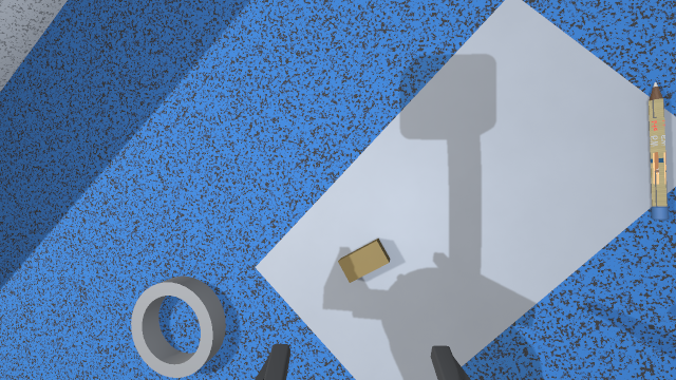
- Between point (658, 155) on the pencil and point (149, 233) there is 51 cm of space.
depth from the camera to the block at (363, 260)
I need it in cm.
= 30.1
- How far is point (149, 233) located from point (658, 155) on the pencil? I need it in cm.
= 51
